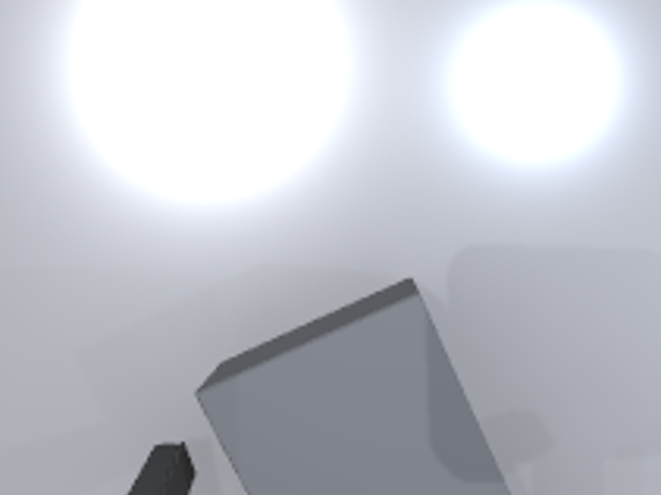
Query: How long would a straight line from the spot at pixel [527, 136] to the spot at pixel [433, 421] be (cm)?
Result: 5.9 cm
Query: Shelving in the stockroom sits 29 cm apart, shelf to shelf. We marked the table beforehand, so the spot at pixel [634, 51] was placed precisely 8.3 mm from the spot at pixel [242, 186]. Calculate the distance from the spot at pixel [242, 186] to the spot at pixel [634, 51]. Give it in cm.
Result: Roughly 8.3 cm. The 8.3 mm figure must have the wrong number or unit.
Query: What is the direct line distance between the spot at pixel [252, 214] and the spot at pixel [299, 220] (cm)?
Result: 0.9 cm
